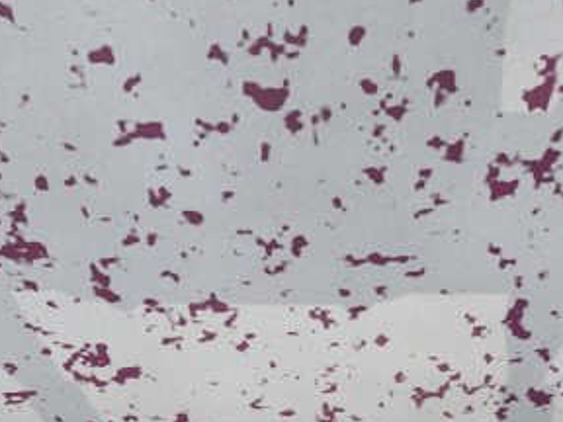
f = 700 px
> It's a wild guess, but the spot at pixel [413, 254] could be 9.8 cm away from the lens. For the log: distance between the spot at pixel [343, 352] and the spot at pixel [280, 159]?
~3.8 cm
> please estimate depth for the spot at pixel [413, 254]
~10.5 cm
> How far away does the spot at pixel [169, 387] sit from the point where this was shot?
~12.3 cm
